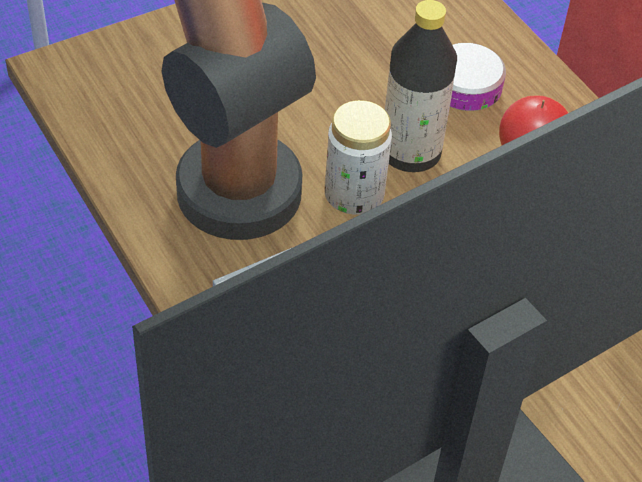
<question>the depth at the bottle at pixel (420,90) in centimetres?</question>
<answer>134.9</answer>
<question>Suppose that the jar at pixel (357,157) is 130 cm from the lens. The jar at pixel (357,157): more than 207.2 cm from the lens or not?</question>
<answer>no</answer>
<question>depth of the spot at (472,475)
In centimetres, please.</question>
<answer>108.6</answer>
